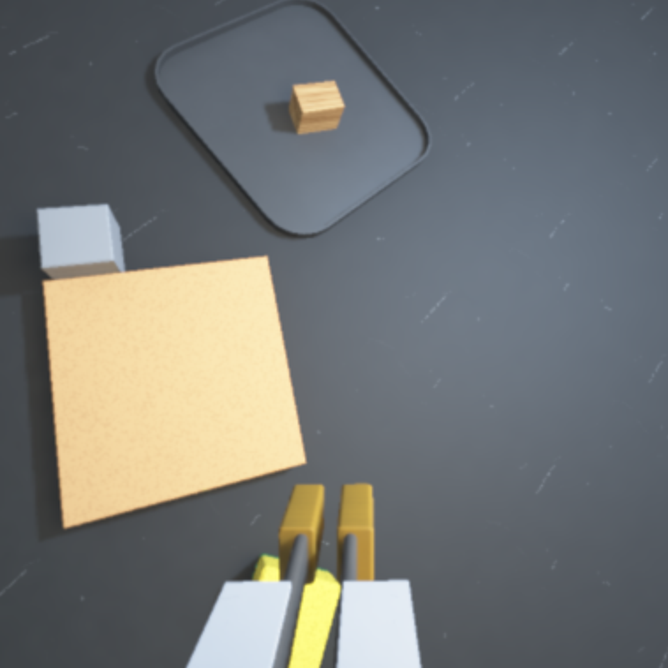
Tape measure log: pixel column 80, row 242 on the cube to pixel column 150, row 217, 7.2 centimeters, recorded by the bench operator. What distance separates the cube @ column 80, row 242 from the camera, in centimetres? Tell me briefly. 33.5 cm from the camera.
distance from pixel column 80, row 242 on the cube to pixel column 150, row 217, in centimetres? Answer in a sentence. I get 7.2 cm.
